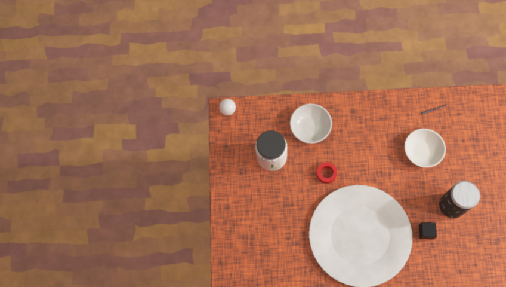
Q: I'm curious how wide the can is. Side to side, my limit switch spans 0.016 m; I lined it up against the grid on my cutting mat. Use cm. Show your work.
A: Distance from the camera ~ 143.2 cm
Edges: (450, 188), (467, 210)
Apparent size = sqrt((467 - 450)**2 + (210 - 188)**2) = 28 px
Focal length ~ 620 px
Actual size = distance from the camera * apparent size / focal length = 143.2 * 28 / 620 = 6.5 cm
